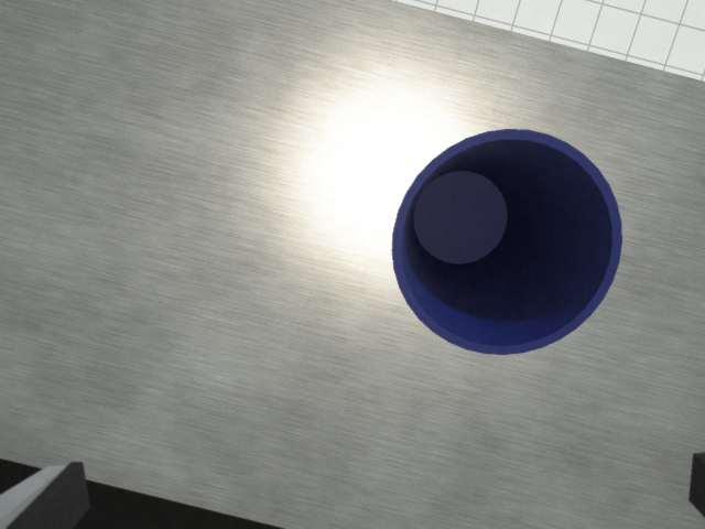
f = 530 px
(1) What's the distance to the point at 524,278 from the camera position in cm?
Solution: 21 cm
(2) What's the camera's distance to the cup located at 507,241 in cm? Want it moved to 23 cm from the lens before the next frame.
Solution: 24.3 cm
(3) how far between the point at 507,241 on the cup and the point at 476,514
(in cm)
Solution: 14.9 cm
